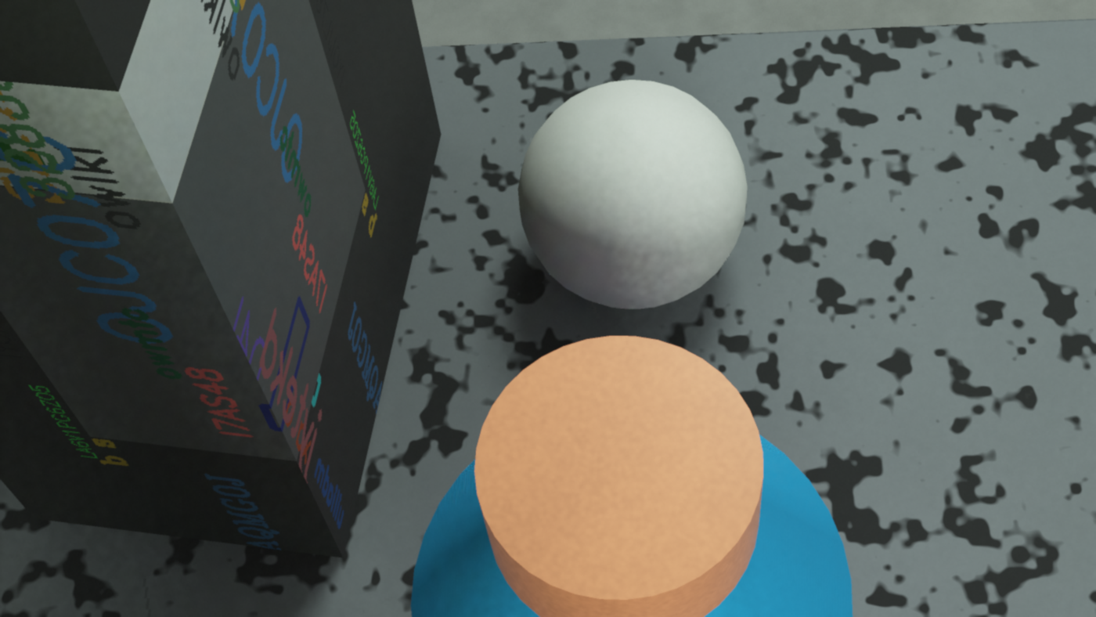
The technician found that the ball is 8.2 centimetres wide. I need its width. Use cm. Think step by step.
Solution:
Actual span = 8.2 cm, as given
So the width is 8.2 cm.
